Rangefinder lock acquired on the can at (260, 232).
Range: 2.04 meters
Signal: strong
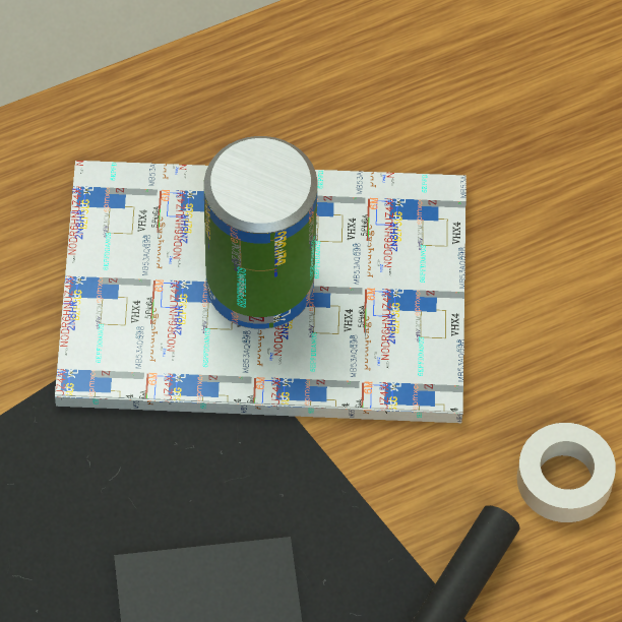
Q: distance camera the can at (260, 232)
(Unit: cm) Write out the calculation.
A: Distance = 204.0 cm (your figure)
So the depth is 204.0 cm.
